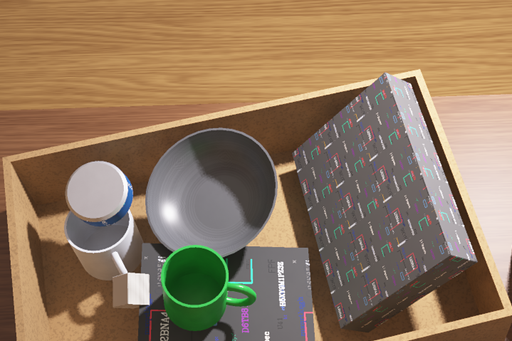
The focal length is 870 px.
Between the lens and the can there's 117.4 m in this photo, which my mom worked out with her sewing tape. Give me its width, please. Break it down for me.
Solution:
117.4 m can't be right, so I'll go by the picture.
Distance ≈ 117.4 cm
Edge pixels: (75, 170), (122, 217)
Size in pixels = √((122 − 75)² + (217 − 170)²) = 66 px
Physical size = distance × size in pixels ÷ focal length = 117.4 × 66 ÷ 870 = 8.9 cm
